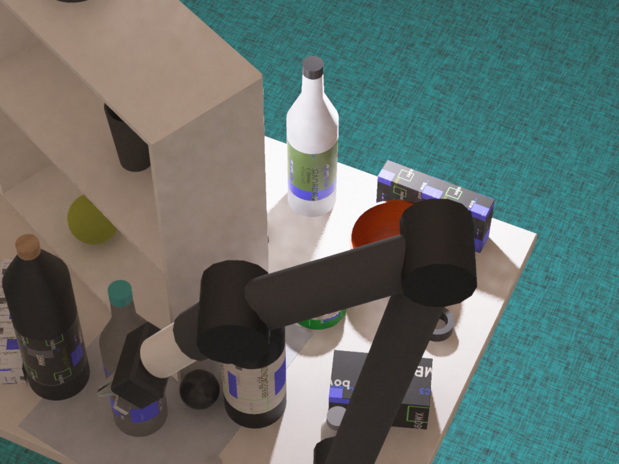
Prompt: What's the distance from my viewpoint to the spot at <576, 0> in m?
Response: 3.82 m

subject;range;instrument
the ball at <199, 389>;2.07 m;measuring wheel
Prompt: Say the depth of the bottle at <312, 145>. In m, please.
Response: 2.19 m

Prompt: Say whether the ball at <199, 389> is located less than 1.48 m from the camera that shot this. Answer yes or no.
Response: No

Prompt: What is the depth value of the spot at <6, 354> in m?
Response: 2.12 m

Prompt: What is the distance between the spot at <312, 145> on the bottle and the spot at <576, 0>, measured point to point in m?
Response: 1.83 m

